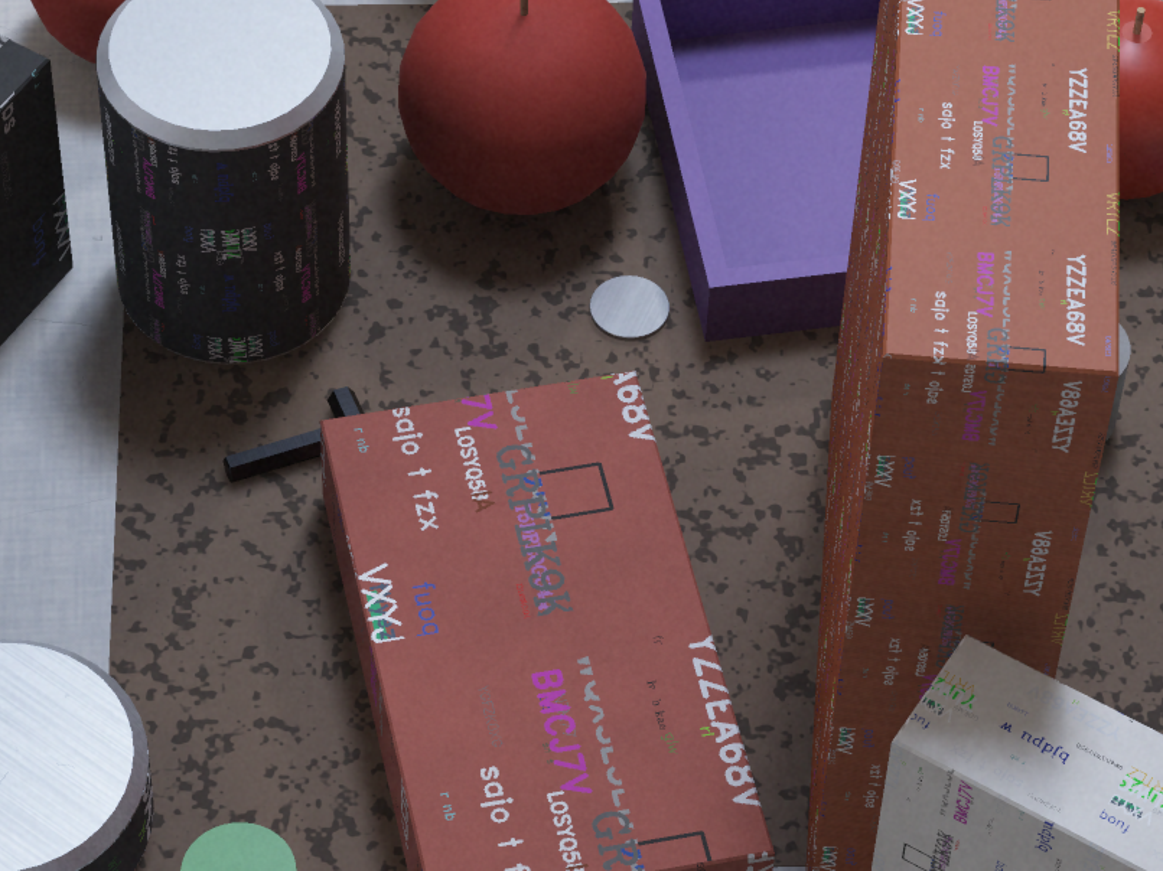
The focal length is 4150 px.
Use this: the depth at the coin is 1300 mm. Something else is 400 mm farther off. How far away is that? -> That would be 1700 mm.
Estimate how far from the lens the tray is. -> That's 1344 mm.
